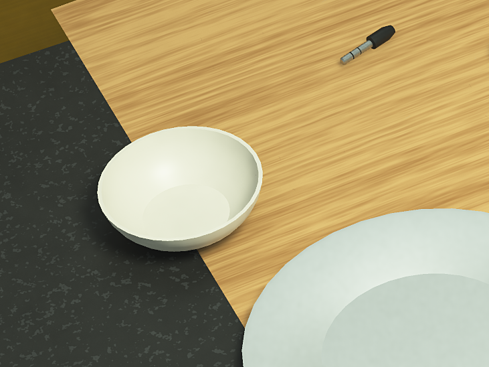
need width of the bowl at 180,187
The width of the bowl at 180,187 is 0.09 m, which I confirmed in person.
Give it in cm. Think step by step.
True size = 9.0 cm (as stated)
No estimate is needed, so the answer is 9.0 cm.
